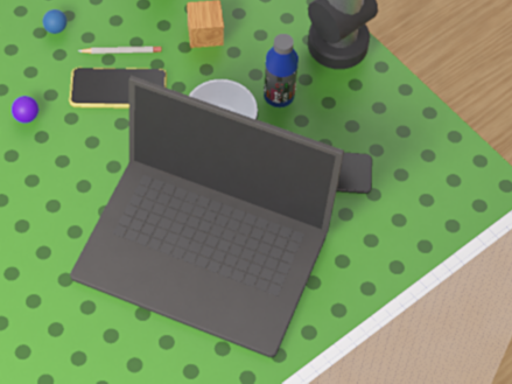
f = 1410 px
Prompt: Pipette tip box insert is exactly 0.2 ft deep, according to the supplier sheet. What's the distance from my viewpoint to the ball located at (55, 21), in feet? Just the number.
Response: 7.6

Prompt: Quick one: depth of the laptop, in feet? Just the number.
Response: 7

